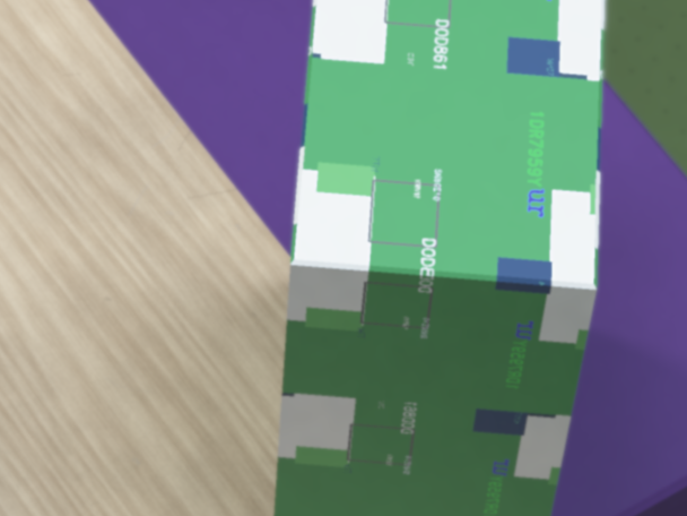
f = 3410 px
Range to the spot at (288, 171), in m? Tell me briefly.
Estimated at 0.894 m.
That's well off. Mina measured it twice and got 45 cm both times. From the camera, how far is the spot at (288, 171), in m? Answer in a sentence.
It's 0.45 m, as stated.
